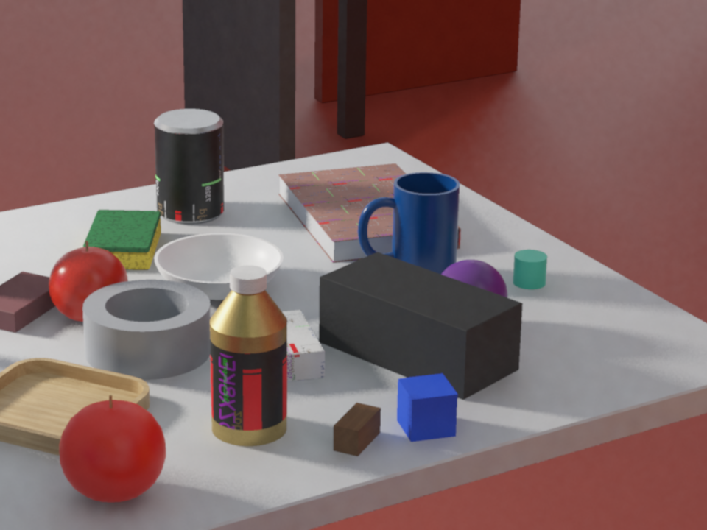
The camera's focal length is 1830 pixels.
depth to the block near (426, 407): 1.54m
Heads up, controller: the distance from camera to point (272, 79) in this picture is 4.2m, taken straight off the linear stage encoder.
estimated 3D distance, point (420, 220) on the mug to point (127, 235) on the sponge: 0.31m
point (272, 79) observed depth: 4.2m
